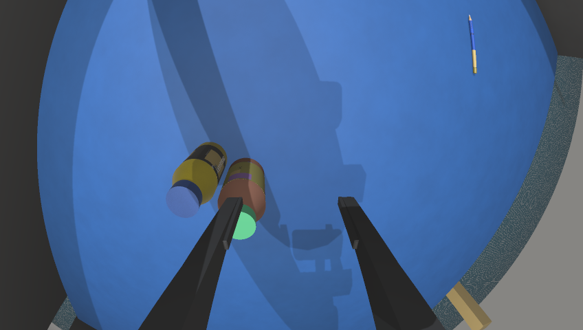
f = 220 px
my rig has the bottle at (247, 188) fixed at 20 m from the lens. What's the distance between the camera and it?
20 m can't be right. It looks like about 20.3 cm.

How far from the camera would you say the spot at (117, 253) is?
Roughly 30.6 cm

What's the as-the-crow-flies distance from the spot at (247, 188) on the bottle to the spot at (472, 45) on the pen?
Roughly 42.7 cm

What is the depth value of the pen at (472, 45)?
Roughly 25.2 cm

